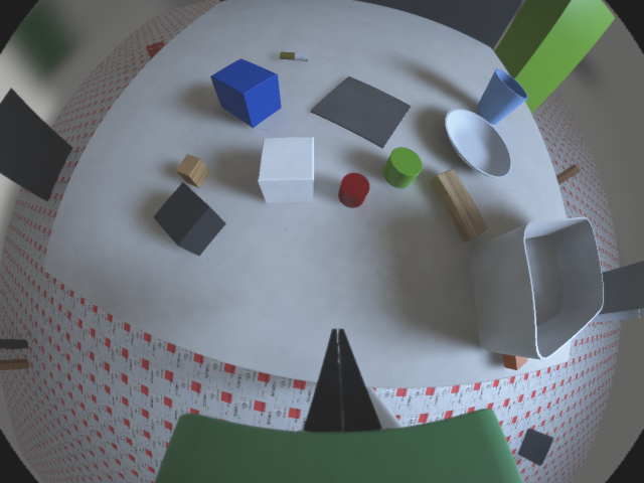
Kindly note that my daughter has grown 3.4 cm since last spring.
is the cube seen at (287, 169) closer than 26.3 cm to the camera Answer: yes
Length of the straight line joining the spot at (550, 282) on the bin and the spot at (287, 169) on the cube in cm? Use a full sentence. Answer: The 3D distance between the spot at (550, 282) on the bin and the spot at (287, 169) on the cube comes to 41.3 cm.
